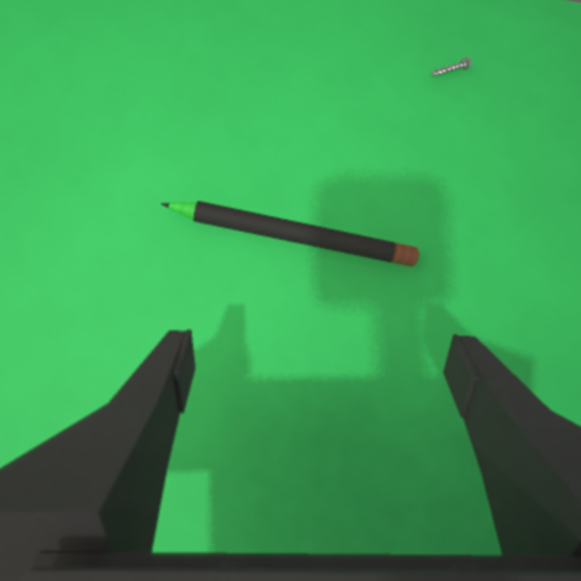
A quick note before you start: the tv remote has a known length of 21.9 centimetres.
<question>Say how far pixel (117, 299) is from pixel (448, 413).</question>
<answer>14.5 centimetres</answer>
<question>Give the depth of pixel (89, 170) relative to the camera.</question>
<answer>19.9 centimetres</answer>
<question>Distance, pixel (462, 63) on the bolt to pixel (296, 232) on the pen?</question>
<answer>15.1 centimetres</answer>
